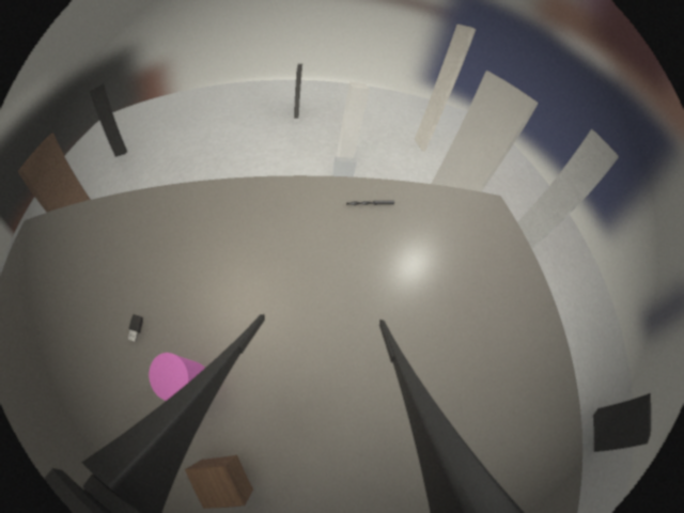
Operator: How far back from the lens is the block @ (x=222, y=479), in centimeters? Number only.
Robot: 10.6
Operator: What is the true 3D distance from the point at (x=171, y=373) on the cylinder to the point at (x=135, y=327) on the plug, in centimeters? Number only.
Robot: 10.9
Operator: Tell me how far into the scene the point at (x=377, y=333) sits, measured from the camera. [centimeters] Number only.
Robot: 24.2
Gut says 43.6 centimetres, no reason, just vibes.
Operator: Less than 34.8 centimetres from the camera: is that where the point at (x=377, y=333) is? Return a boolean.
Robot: True
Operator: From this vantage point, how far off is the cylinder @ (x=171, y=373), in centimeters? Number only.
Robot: 13.8
